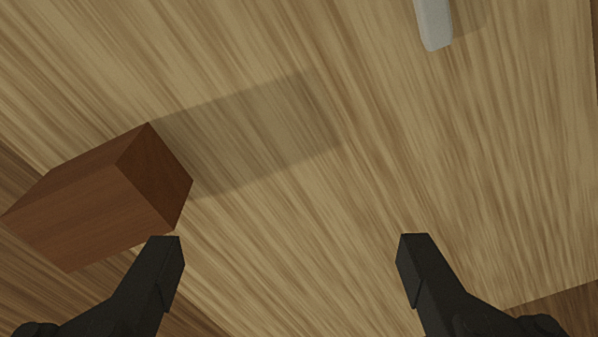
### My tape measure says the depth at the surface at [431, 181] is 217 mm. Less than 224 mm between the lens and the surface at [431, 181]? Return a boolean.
True

